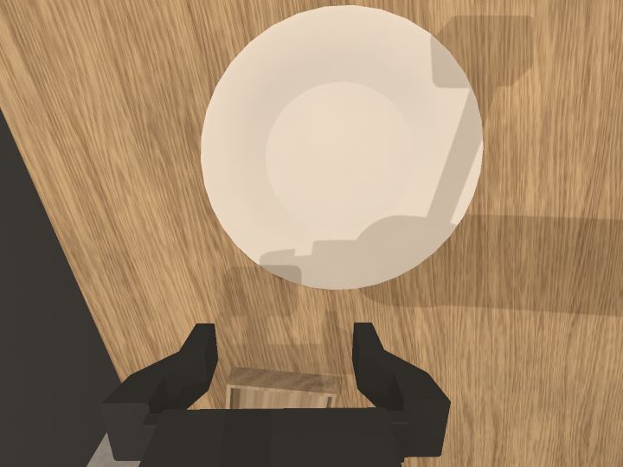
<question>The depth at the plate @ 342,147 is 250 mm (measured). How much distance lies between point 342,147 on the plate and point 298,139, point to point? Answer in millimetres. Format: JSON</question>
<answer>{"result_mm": 30}</answer>
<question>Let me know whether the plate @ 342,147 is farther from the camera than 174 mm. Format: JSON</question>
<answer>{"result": true}</answer>
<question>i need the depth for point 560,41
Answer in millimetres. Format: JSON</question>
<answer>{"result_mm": 232}</answer>
